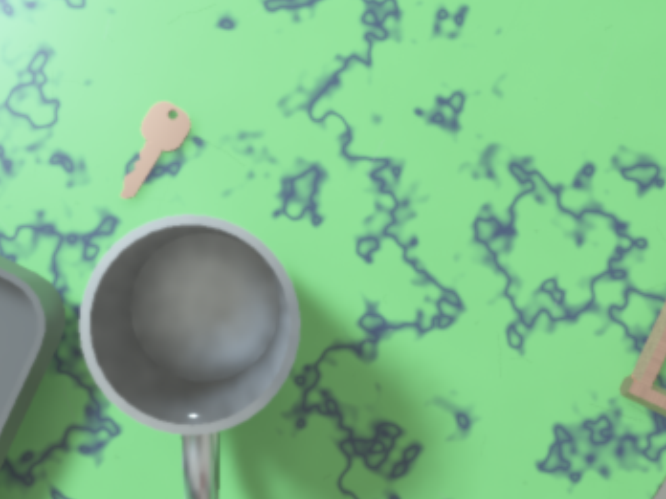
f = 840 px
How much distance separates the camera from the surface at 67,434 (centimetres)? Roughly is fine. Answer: 33
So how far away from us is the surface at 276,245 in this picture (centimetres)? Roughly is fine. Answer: 34
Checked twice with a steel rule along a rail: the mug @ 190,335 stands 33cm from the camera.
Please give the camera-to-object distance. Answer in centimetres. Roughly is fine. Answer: 33
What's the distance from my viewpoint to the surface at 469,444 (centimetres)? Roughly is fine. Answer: 35
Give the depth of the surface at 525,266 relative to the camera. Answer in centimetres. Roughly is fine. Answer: 35
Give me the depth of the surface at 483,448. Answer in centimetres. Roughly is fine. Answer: 35
